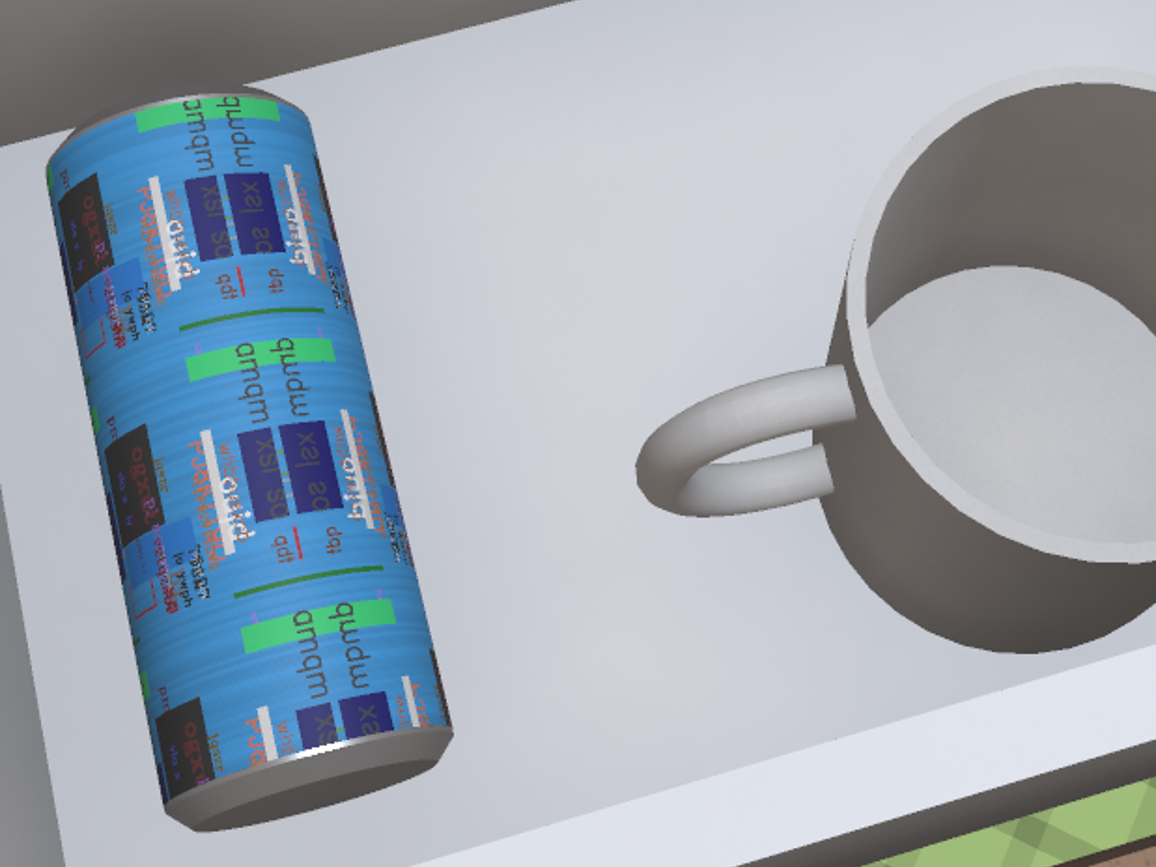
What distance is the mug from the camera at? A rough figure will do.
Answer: Approximately 18 inches.
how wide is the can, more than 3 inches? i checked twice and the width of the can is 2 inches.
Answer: No
